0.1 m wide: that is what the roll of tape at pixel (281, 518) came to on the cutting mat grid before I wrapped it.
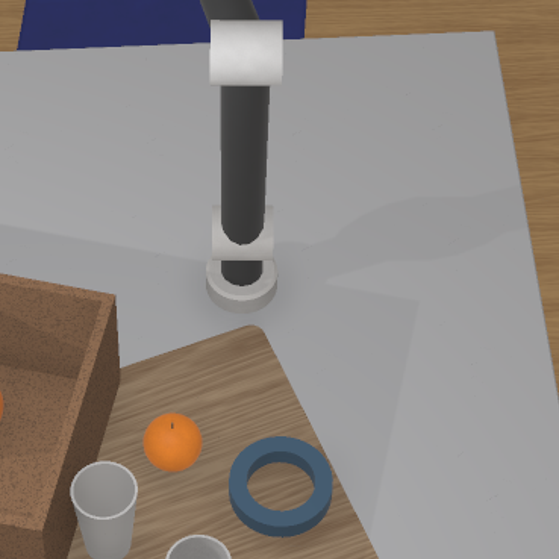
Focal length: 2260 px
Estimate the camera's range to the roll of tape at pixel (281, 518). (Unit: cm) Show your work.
Actual size = 10.0 cm (given)
Opposite edges: (229, 487), (332, 487)
Size in pixels = 332 − 229 = 103 px
Depth = focal length × actual size ÷ size in pixels = 2260 × 10.0 ÷ 103 = 219.4 cm
